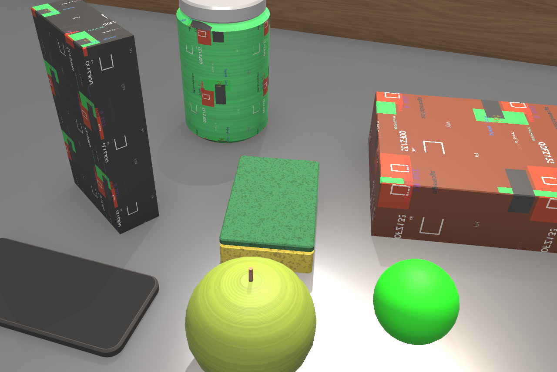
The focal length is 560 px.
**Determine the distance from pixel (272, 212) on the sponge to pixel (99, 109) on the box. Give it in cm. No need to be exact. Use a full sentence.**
A straight line from pixel (272, 212) on the sponge to pixel (99, 109) on the box would be 15cm long.

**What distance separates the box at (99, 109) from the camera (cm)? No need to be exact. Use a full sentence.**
In camera coordinates, the box at (99, 109) has a depth of 39cm.

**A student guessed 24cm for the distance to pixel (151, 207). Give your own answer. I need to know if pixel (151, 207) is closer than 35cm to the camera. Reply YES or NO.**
NO

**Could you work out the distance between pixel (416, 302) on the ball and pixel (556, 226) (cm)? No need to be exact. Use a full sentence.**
Measured point to point, pixel (416, 302) on the ball and pixel (556, 226) are 16cm apart.

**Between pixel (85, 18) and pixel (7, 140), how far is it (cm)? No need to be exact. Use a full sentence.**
Between pixel (7, 140) and pixel (85, 18), the distance is 23cm.

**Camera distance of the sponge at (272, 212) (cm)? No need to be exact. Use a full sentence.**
Seen from the camera, the sponge at (272, 212) lies at a depth of 44cm.

